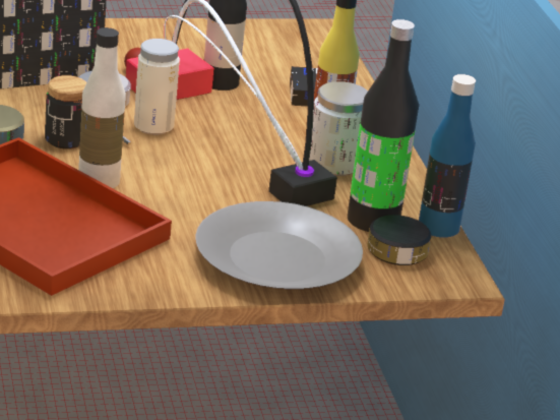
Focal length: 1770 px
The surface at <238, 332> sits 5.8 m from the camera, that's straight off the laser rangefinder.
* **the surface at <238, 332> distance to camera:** 5.8 m
